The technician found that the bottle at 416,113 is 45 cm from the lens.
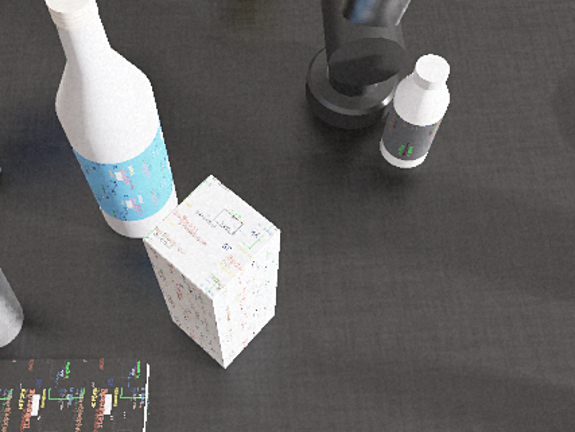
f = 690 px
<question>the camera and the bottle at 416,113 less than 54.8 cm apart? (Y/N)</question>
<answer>Y</answer>
